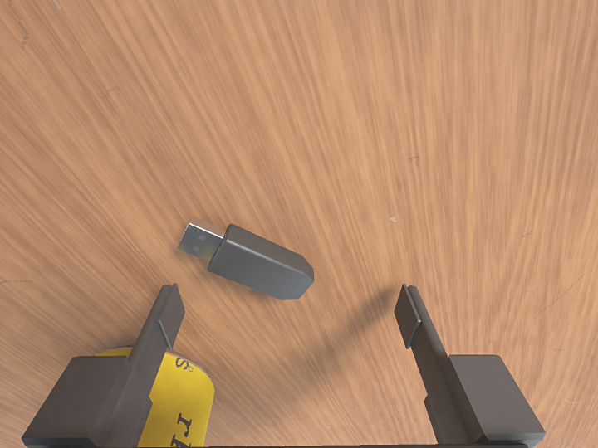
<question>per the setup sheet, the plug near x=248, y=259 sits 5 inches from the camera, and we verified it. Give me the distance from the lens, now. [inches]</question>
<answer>5 inches</answer>
